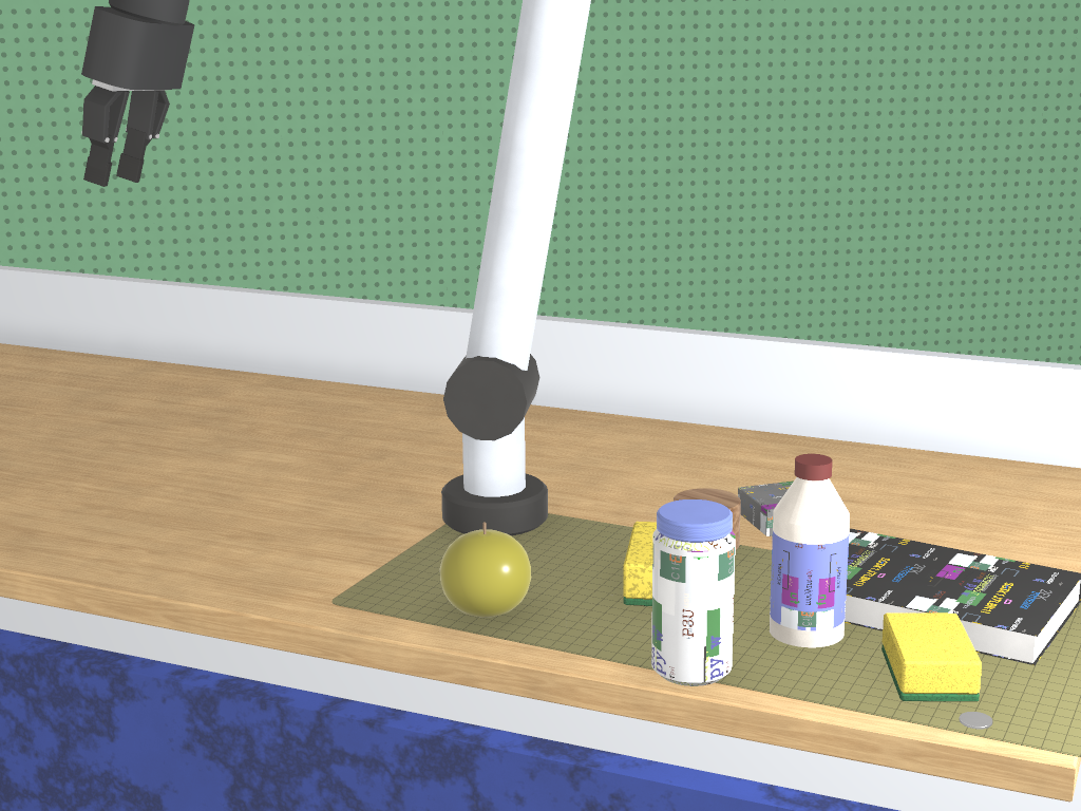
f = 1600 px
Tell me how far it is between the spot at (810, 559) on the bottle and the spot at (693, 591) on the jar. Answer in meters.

0.13 m

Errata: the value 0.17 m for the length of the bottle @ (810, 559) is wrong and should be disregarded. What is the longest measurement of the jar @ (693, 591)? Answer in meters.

0.14 m

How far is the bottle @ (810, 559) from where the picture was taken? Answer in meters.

1.29 m

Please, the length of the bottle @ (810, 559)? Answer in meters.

0.16 m

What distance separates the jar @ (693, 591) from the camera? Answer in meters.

1.22 m

